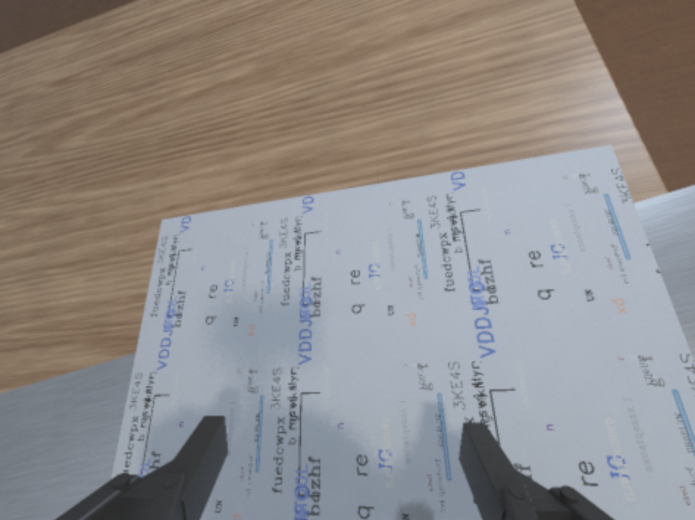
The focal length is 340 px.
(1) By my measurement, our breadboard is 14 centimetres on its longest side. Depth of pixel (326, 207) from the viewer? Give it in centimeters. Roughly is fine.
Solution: approximately 22 centimetres
